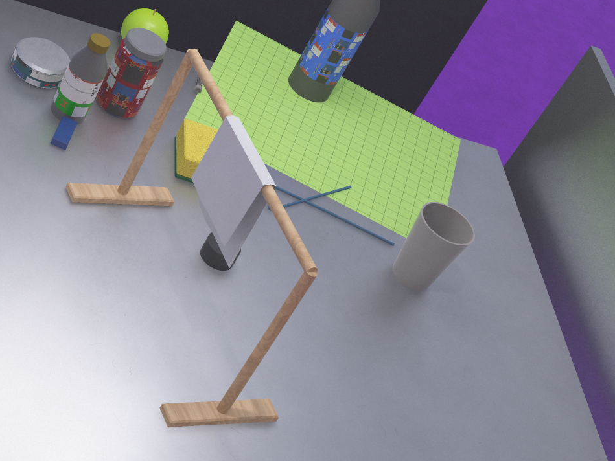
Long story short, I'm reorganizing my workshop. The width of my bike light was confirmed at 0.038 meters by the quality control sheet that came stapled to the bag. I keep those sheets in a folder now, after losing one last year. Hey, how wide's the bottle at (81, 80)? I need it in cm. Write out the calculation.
Distance ≈ 204.4 cm
Edges: (66, 70), (99, 85)
Span in the image = √((99 - 66)² + (85 - 70)²) = 36 px
Focal length ≈ 1430 px
Physical span = distance × span in the image / focal length = 204.4 × 36 / 1430 = 5.1 cm
